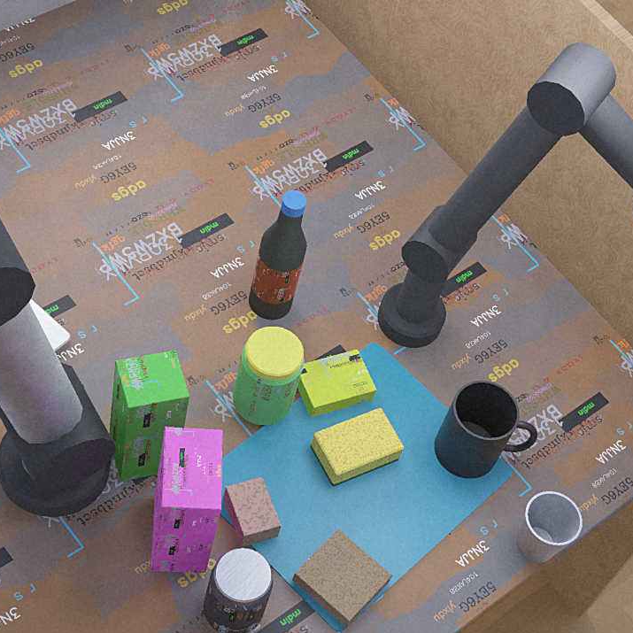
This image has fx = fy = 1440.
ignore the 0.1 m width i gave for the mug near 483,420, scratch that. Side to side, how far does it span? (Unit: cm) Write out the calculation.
Depth ~ 187.7 cm
Endpoints: (437, 458), (515, 403)
Apparent span = sqrt((515 - 437)**2 + (458 - 403)**2) = 95 px
True span = depth * apparent span / focal length = 187.7 * 95 / 1440 = 12.4 cm
